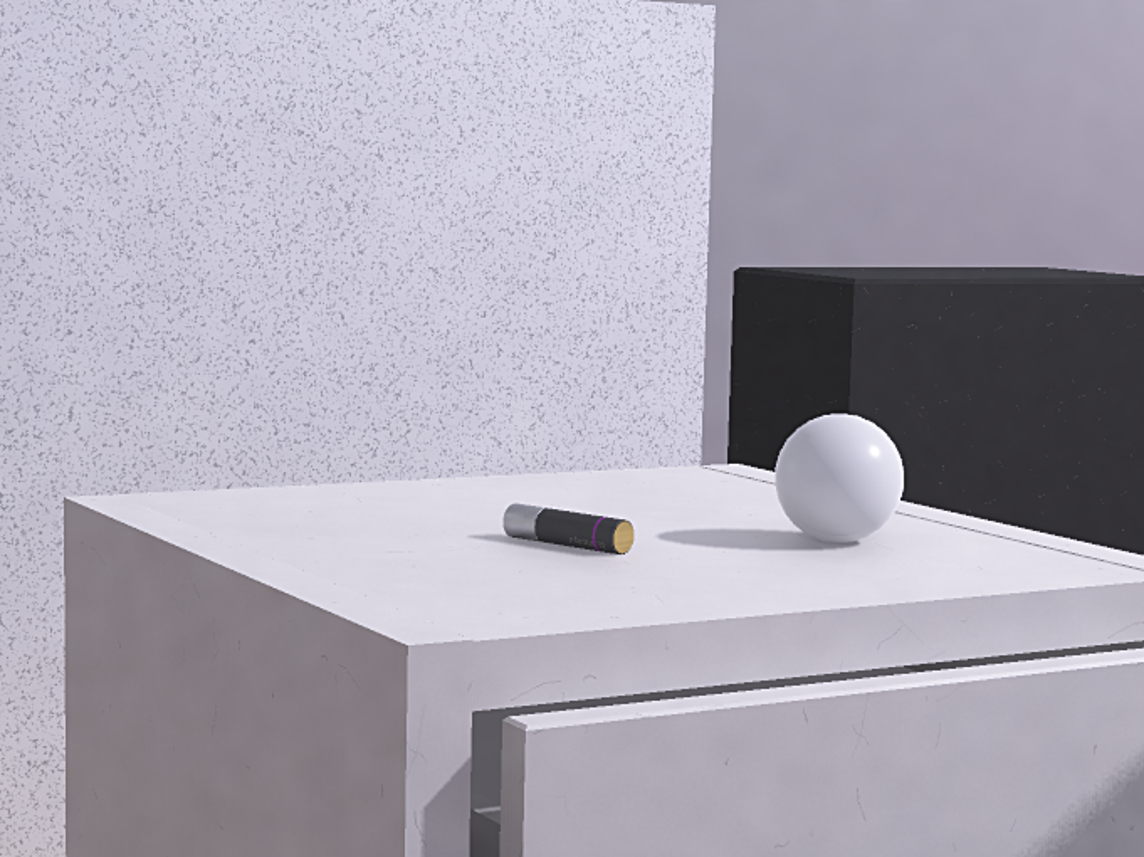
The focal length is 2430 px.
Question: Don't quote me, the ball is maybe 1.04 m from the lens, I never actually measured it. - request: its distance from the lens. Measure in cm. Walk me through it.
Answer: True span ~ 3.9 cm
Endpoints: (775, 478), (902, 478)
Apparent span = 902 - 775 = 127 px
Depth = focal length * true span / apparent span = 2430 * 3.9 / 127 = 74.6 cm
